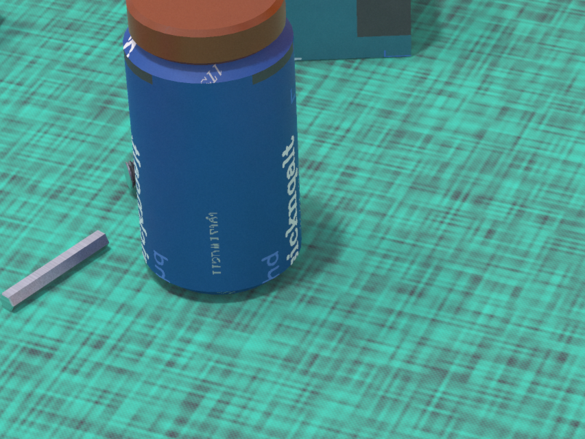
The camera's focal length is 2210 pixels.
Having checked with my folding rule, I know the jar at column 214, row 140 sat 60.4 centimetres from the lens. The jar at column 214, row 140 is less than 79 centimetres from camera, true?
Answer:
yes
